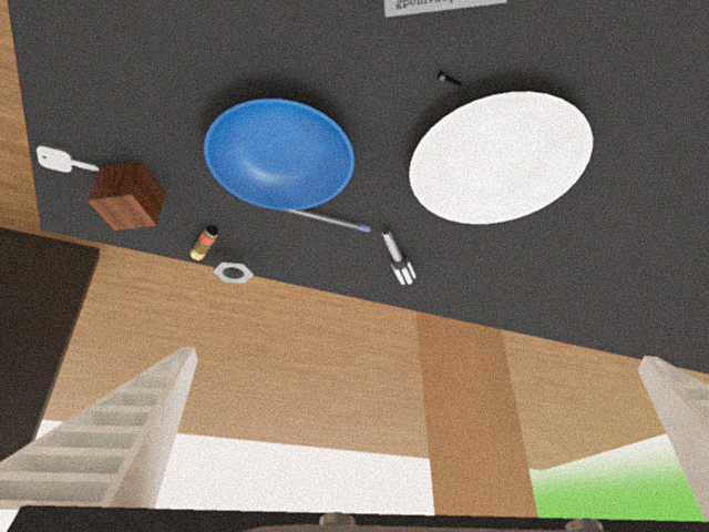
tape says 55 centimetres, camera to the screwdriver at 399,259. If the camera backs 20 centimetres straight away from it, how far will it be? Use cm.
75 centimetres.
